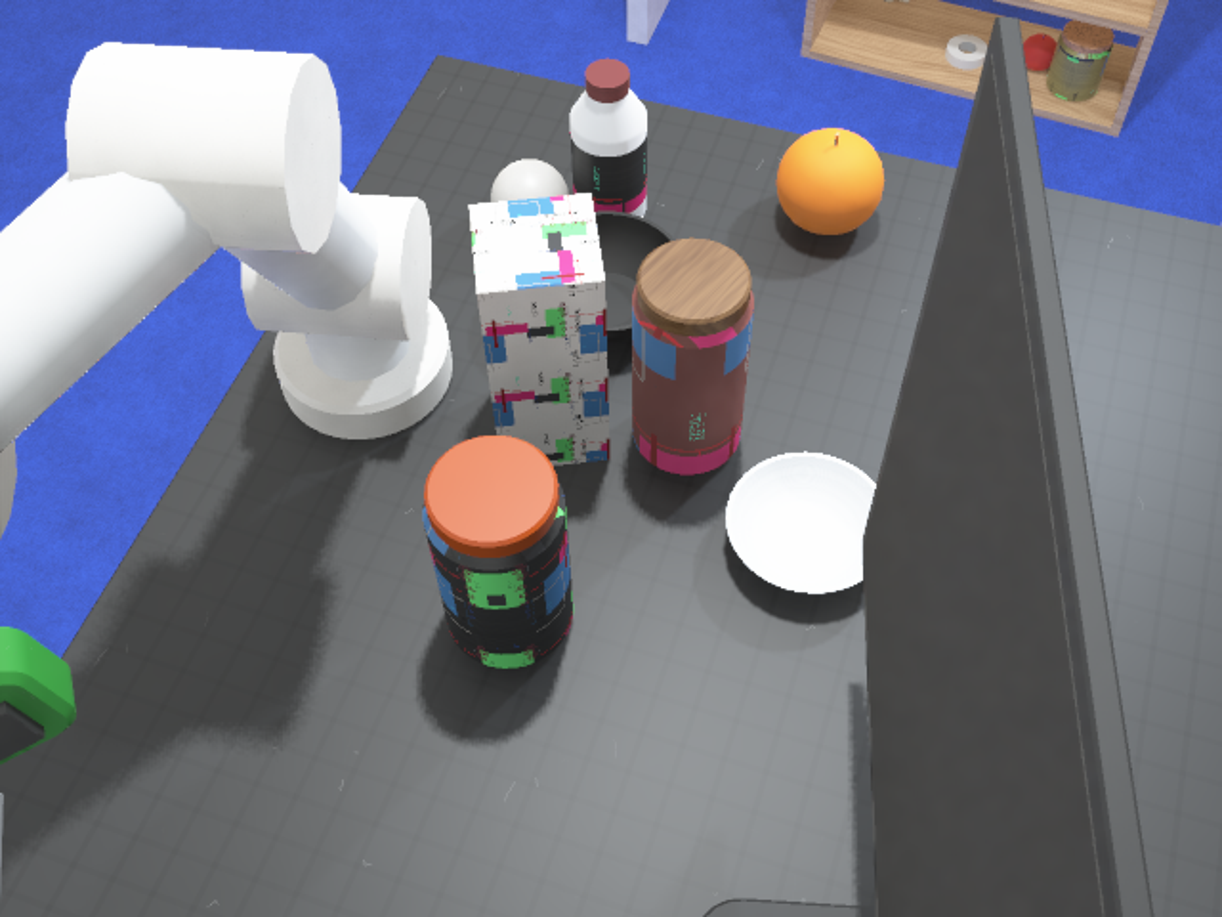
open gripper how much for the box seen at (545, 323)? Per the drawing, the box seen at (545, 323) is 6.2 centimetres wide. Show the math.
Actual size ≈ 6.2 cm (as stated)
No estimate is needed, so the answer is 6.2 cm.
